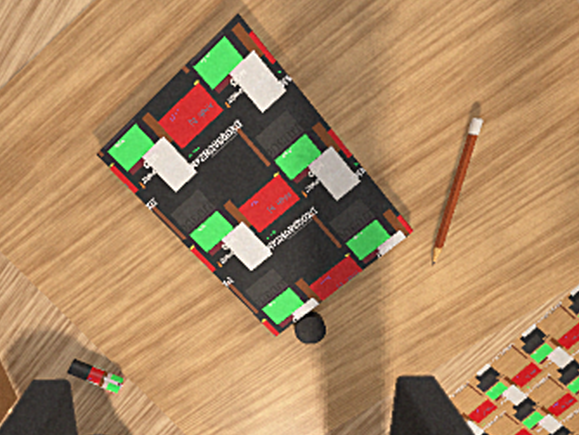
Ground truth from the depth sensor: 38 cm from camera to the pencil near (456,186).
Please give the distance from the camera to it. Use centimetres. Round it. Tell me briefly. The pencil near (456,186) sits 38 cm from the camera.
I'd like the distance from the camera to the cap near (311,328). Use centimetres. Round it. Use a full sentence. In camera coordinates, the cap near (311,328) has a depth of 40 cm.
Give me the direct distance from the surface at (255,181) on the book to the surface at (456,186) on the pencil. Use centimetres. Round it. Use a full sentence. The Euclidean distance from the surface at (255,181) on the book to the surface at (456,186) on the pencil measures 16 cm.
